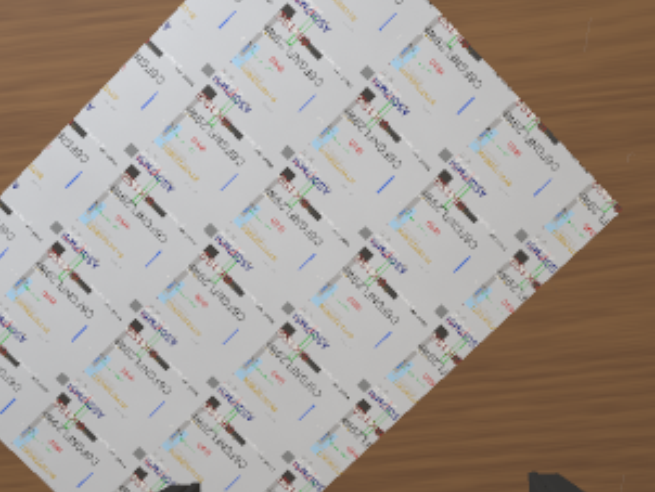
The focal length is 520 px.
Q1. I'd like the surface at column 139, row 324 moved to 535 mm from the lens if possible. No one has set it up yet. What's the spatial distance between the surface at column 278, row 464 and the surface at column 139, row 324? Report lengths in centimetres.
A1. 9.7

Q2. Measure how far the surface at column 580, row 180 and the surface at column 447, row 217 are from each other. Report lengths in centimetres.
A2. 6.4

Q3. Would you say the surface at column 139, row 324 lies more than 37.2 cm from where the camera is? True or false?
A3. false

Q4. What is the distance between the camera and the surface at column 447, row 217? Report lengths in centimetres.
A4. 24.2

